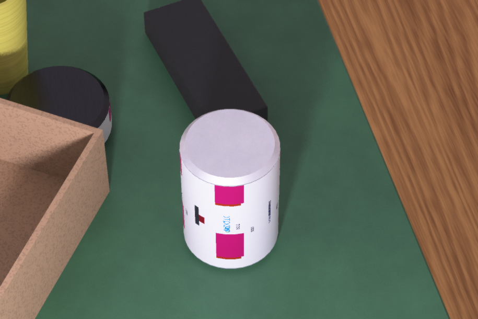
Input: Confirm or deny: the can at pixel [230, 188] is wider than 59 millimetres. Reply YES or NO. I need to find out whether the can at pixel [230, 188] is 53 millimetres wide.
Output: YES
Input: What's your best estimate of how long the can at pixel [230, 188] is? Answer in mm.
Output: 126 millimetres
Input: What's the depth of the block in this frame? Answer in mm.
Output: 1301 millimetres
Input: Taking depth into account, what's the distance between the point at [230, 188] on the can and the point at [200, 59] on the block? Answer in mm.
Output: 215 millimetres
